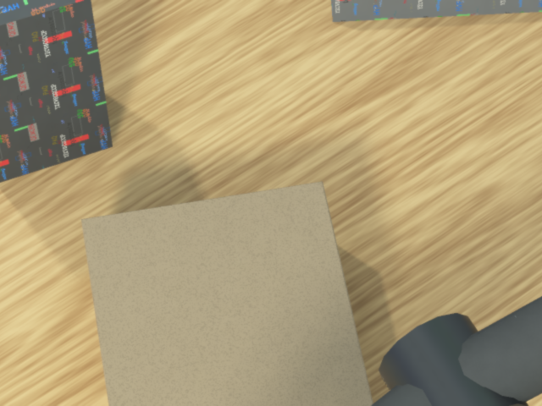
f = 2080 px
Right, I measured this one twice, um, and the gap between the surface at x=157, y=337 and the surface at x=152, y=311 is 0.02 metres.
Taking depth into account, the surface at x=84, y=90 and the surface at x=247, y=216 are 0.15 metres apart.
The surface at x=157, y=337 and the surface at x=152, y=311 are 0.02 metres apart.
